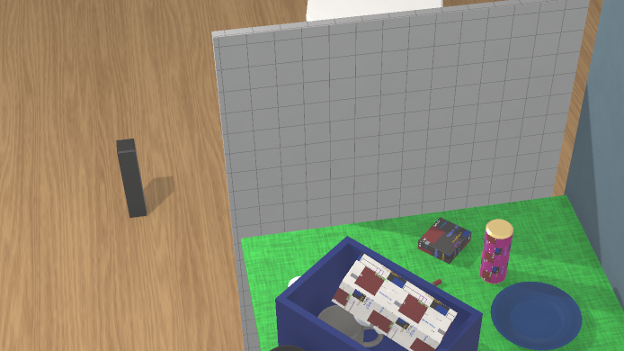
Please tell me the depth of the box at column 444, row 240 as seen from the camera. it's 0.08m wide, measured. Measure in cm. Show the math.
True size = 8.0 cm, as given
Edge pixels: (427, 231), (462, 249)
Apparent size = √((462 − 427)² + (249 − 231)²) = 39 px
Focal length ≈ 1080 px
Distance = focal length × true size / apparent size = 1080 × 8.0 / 39 = 221.5 cm
